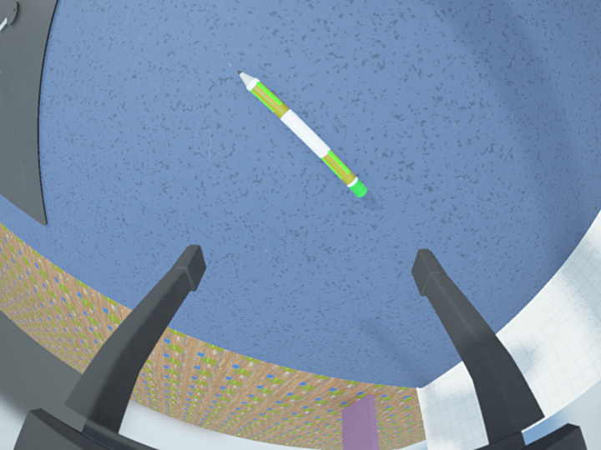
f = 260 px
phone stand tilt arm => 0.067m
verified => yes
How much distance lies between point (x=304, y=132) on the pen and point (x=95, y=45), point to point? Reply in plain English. A straight line from point (x=304, y=132) on the pen to point (x=95, y=45) would be 0.175m long.
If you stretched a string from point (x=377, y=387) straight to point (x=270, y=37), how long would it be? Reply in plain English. As the crow flies, point (x=377, y=387) to point (x=270, y=37) is 2.207m.
